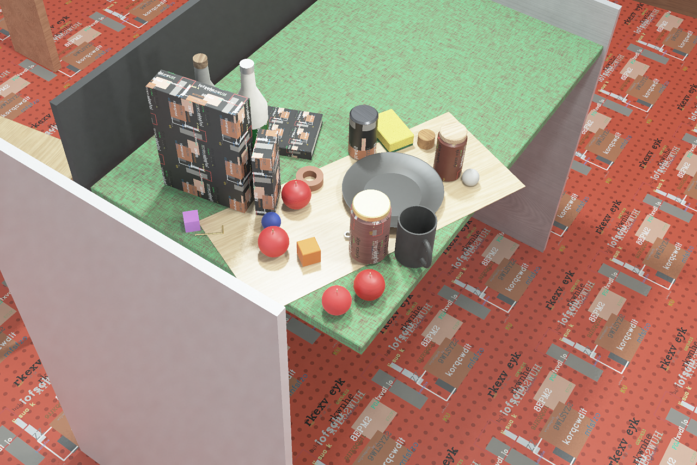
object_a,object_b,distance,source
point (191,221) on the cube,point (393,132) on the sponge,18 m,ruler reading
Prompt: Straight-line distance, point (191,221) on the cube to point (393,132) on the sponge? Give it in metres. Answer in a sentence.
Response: It looks closer to 0.53 m, so I'd double-check that 18 m.

